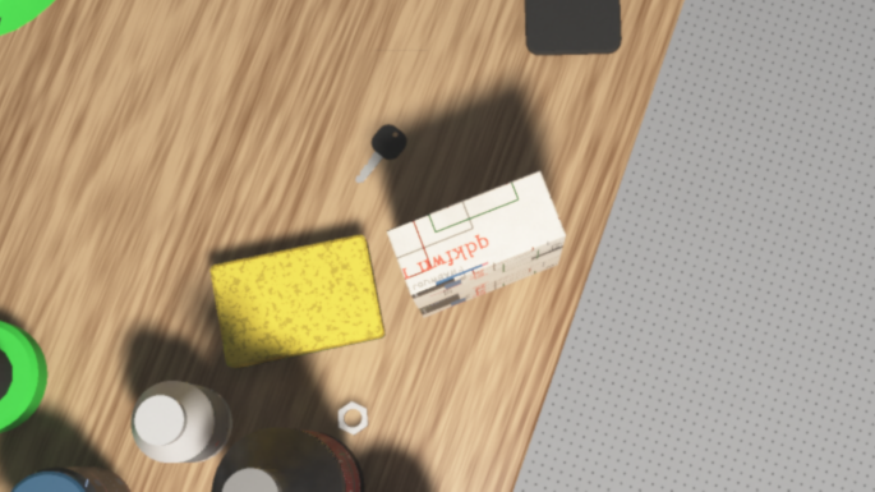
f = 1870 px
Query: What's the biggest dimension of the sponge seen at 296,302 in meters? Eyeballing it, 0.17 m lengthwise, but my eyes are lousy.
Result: 0.11
